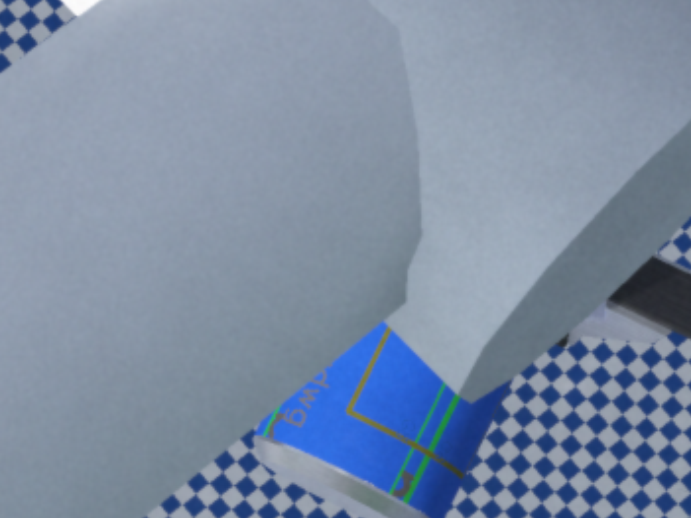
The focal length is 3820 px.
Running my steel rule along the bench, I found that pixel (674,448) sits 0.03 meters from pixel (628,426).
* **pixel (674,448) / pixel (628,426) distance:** 0.03 meters
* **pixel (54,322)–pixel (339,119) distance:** 0.07 meters
